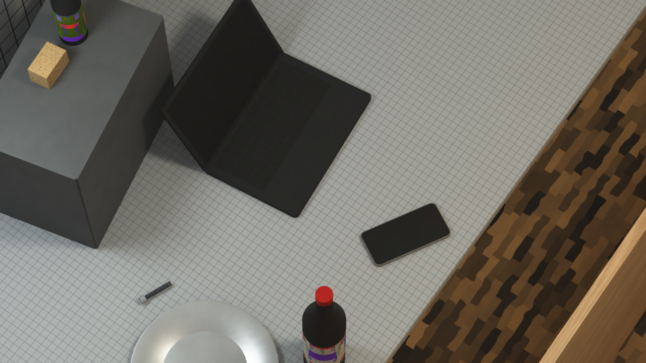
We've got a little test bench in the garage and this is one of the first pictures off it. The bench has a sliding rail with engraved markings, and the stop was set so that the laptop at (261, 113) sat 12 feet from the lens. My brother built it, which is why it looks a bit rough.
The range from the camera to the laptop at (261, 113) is 12 feet.
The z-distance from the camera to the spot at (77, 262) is 11.6 feet.
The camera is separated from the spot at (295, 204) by 11.7 feet.
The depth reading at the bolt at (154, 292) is 11.4 feet.
